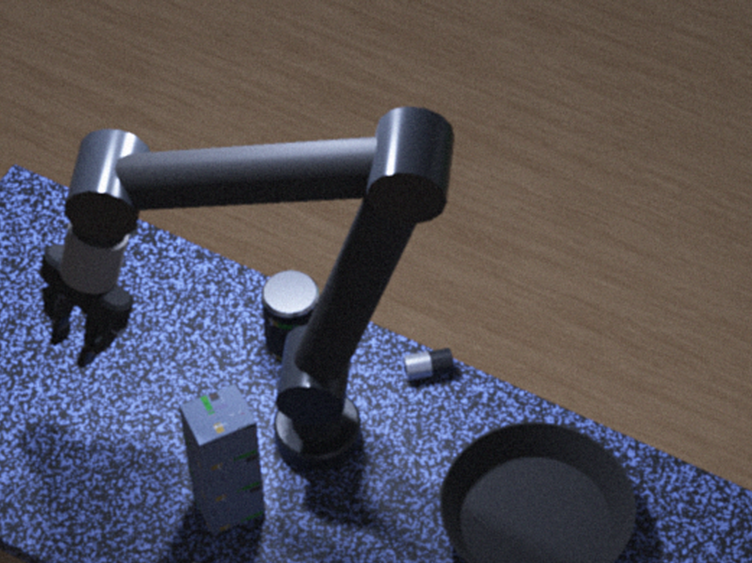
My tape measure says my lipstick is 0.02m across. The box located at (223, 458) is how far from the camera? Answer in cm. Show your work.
Physical size ~ 9.0 cm
Endpoints: (188, 465), (259, 454)
Size in pixels = sqrt((259 - 188)**2 + (465 - 454)**2) = 72 px
Focal length ~ 2030 px
Depth = focal length * physical size / size in pixels = 2030 * 9.0 / 72 = 253.8 cm
